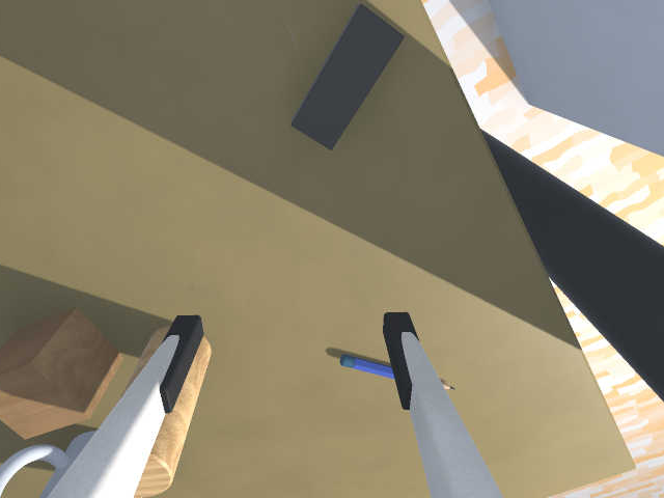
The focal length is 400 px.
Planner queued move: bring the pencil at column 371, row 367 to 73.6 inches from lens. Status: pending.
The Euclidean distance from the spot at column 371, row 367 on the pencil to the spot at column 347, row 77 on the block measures 7.1 inches.
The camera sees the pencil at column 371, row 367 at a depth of 10.4 inches.
